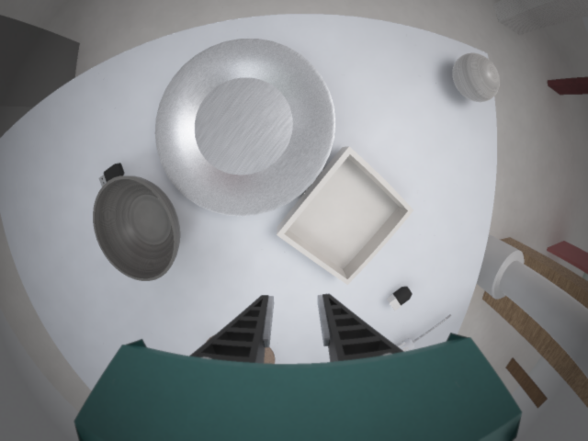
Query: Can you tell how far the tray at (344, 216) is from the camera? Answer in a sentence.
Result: The depth is 8.8 inches.
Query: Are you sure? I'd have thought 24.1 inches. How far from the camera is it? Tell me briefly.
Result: Around 8.8 inches.
